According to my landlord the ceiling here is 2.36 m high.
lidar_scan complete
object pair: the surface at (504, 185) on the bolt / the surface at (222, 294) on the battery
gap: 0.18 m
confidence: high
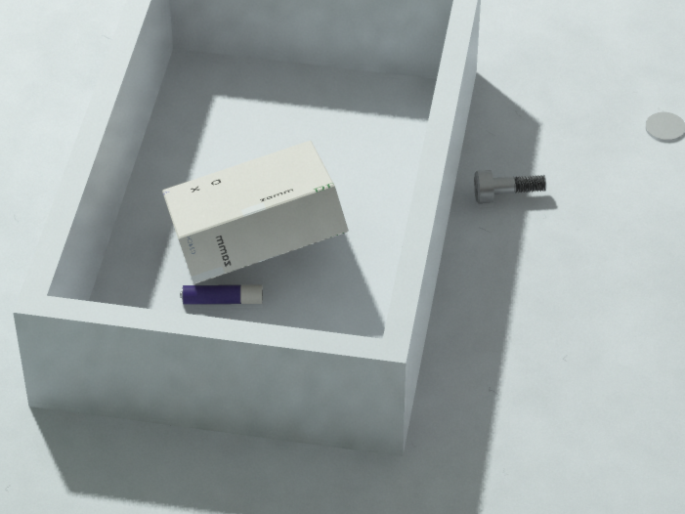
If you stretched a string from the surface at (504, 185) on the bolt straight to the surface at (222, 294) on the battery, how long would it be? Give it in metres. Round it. 0.18 m.
